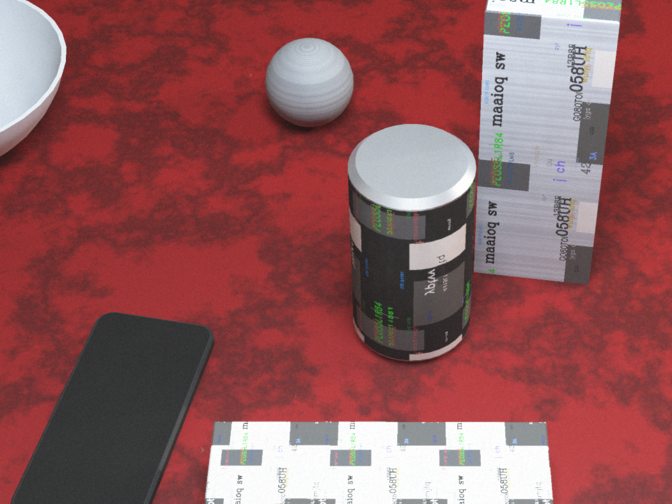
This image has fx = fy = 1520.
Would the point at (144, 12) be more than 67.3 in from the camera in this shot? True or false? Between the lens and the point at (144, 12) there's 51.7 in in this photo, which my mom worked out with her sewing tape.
False.
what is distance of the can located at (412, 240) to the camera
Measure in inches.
36.8 in.
